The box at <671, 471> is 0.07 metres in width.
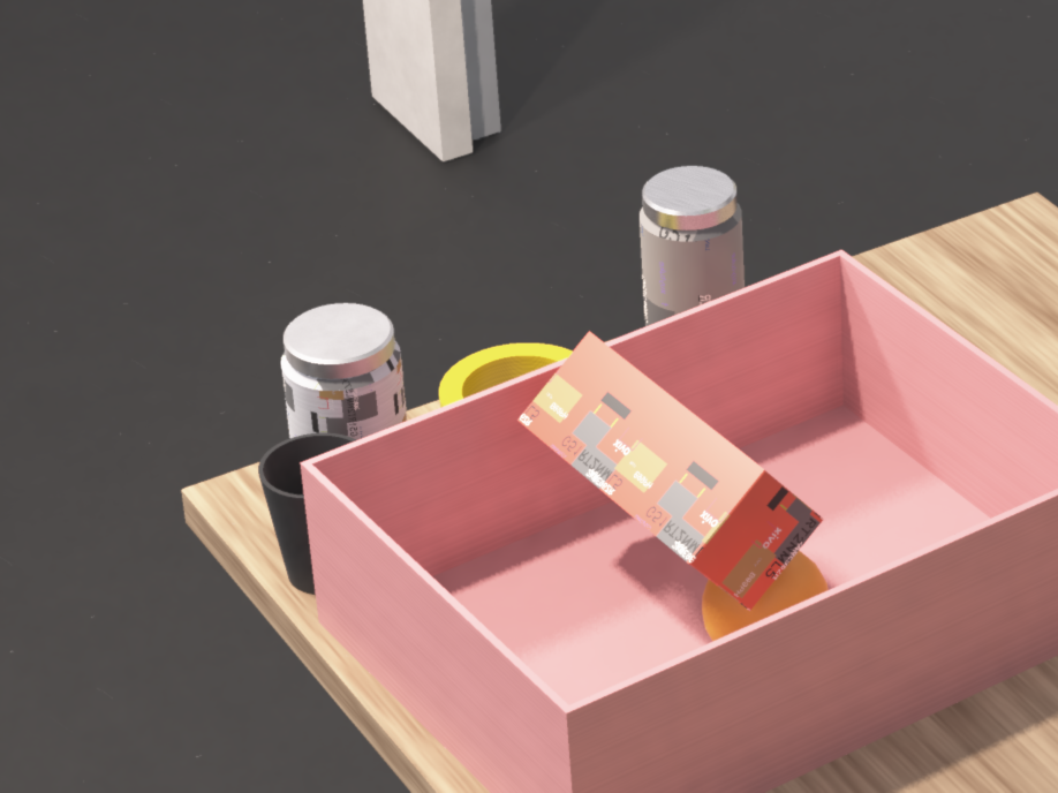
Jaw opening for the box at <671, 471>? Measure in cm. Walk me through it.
Physical size: about 7.0 cm (as stated)
So the width is 7.0 cm.
